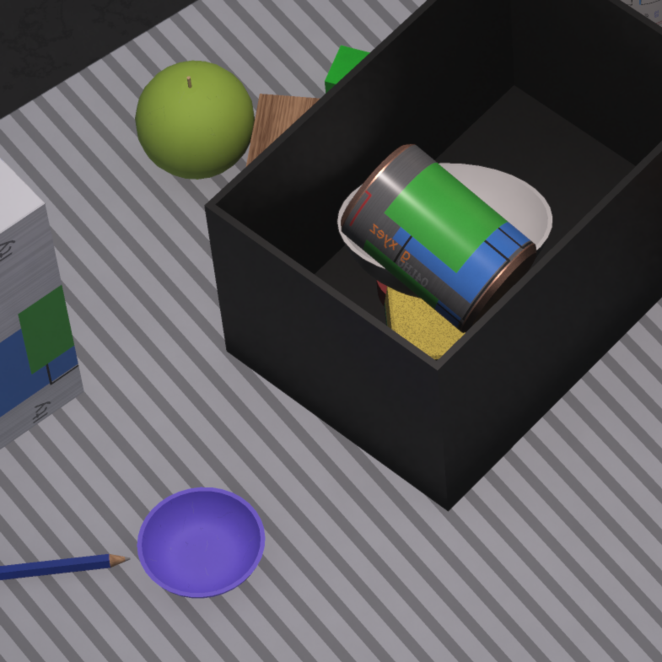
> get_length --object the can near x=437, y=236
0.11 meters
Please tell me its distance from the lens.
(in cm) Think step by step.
Real span ≈ 11.0 cm (as stated)
Edge pixels: (367, 178), (504, 293)
Span in the image = √((504 − 367)² + (293 − 178)²) = 179 px
Focal length ≈ 4130 px
Depth = focal length × real span ÷ span in the image = 4130 × 11.0 ÷ 179 = 253.8 cm
